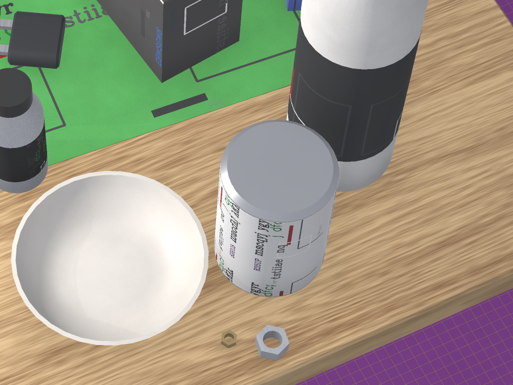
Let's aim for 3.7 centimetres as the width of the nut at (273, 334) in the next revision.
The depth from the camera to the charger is 128.1 centimetres.
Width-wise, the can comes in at 7.2 centimetres.
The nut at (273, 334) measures 2.1 centimetres across.
